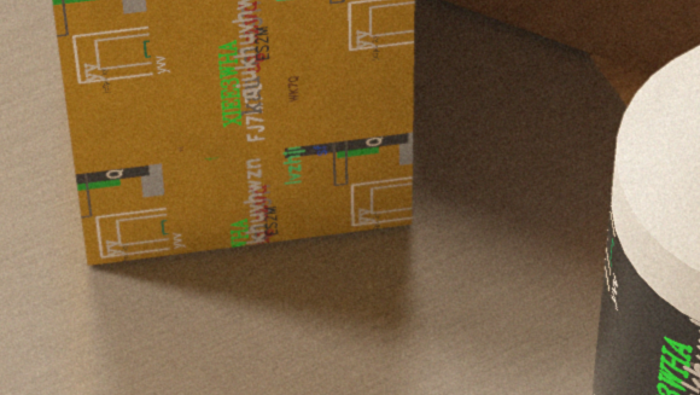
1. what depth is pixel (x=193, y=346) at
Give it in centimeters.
About 52.9 centimetres.
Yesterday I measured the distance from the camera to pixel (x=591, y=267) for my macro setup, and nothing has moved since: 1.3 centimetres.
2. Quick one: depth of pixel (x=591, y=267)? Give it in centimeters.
It looks closer to 54.1 centimetres, so I'd double-check that 1.3 centimetres.
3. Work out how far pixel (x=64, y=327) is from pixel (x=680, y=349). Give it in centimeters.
About 14.1 centimetres.
